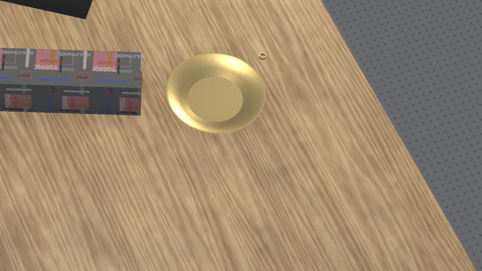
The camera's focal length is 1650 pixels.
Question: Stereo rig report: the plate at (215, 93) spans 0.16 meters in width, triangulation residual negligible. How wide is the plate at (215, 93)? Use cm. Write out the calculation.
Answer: True size = 16.0 cm (given)
No estimate is needed, so the answer is 16.0 cm.
